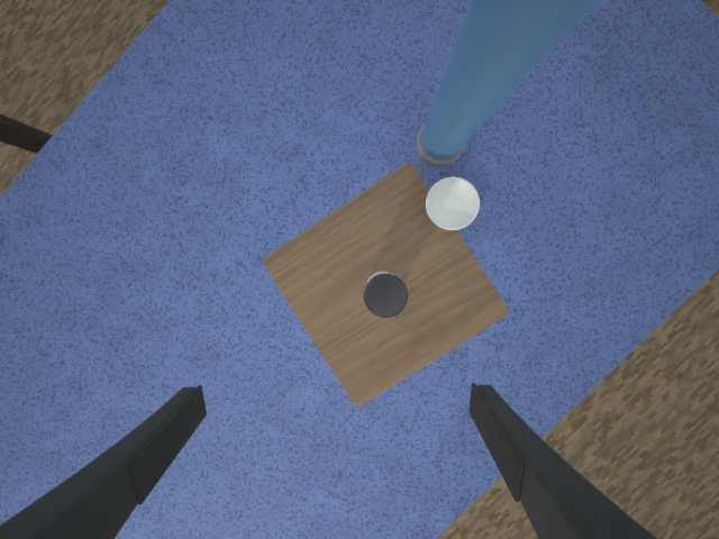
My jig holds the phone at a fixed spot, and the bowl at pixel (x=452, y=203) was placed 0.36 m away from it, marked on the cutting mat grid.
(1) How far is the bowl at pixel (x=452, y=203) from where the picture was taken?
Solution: 0.36 m
